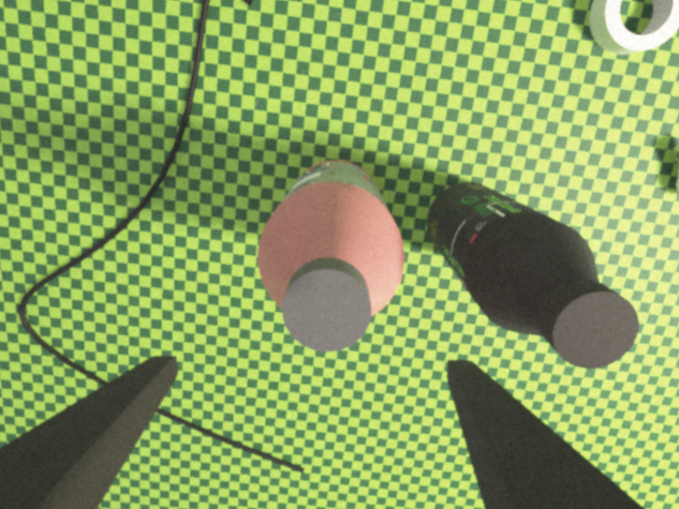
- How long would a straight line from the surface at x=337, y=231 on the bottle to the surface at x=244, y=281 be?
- 18.8 centimeters
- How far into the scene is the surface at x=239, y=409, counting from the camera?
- 38.3 centimeters
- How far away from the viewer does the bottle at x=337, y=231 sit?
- 17.9 centimeters
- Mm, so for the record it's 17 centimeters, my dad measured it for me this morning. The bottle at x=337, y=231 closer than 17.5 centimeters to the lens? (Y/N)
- Y
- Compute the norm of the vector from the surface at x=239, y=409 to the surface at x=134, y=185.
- 18.6 centimeters
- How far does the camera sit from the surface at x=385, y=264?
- 18 centimeters
